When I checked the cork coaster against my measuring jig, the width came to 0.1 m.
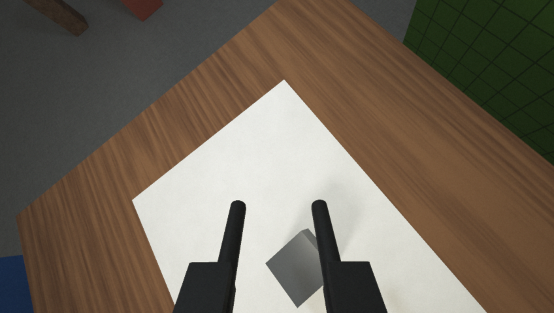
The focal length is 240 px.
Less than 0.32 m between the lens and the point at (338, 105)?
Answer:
Yes
